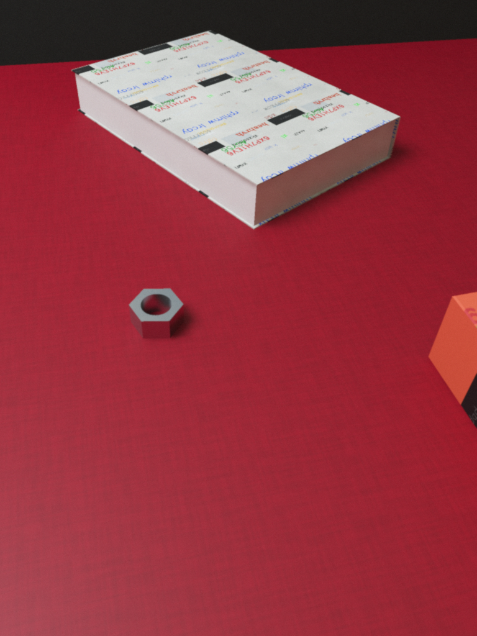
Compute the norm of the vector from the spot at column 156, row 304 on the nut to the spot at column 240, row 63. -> roughly 27.4 cm
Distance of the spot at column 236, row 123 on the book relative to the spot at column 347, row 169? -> roughly 8.9 cm
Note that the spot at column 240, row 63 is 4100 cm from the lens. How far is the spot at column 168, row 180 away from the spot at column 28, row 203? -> roughly 9.9 cm
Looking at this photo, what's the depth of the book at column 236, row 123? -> roughly 43.3 cm
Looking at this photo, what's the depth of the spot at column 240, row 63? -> About 50.9 cm, going by the photo. Is 4100 cm a typo?
